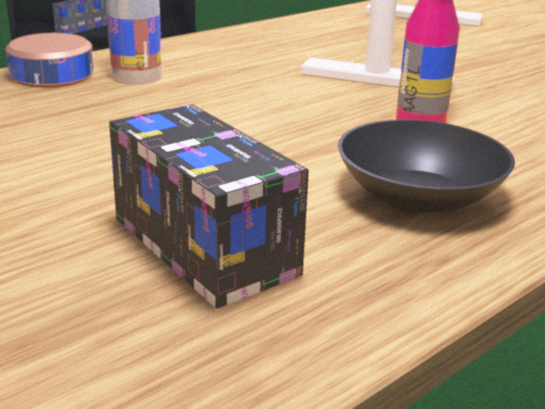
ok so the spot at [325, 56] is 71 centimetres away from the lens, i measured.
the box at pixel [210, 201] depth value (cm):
32
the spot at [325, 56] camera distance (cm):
71
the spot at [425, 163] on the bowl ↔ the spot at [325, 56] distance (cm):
26
